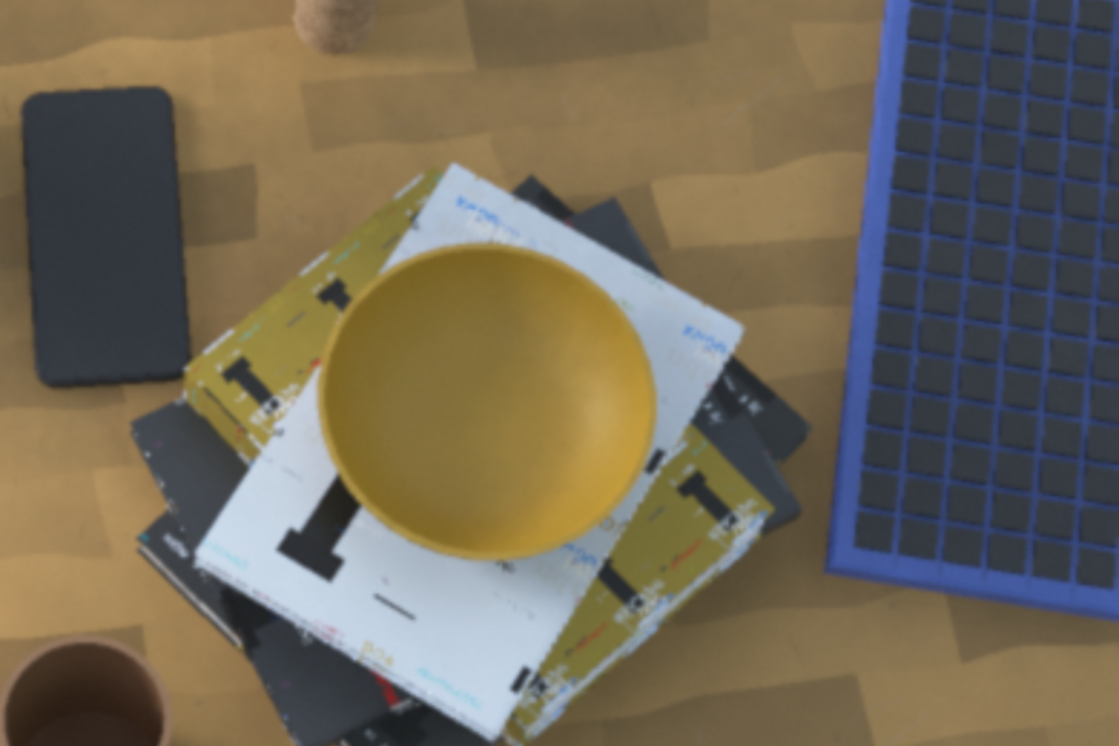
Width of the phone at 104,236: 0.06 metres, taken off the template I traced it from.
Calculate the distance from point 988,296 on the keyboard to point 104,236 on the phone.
0.35 metres
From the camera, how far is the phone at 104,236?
1.34 metres
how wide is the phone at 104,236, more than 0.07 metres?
no
